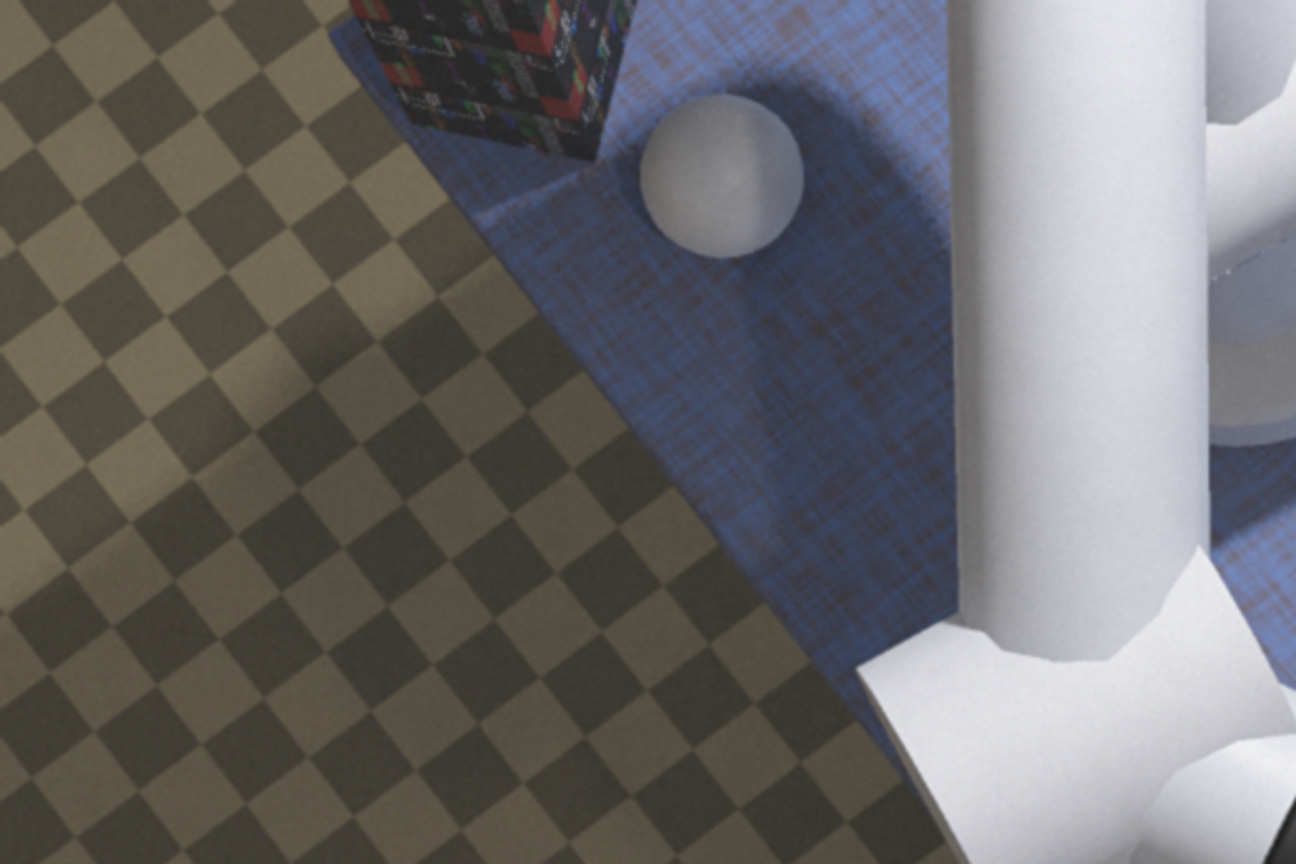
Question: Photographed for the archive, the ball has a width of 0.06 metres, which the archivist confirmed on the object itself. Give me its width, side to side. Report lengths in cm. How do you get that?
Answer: Real size ≈ 6.0 cm, as given
There's nothing to calculate: the width is 6.0 cm.
